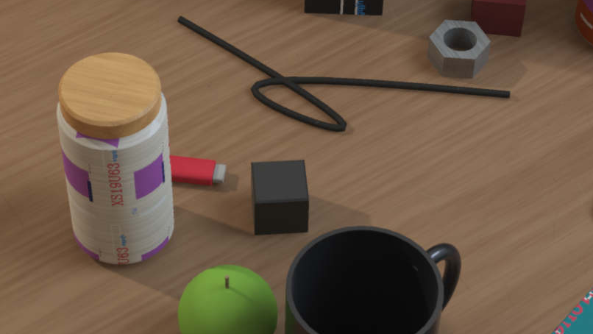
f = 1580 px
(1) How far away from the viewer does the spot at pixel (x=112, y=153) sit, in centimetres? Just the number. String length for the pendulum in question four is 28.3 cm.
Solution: 93.5
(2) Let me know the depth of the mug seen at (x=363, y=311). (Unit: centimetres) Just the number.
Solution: 96.9
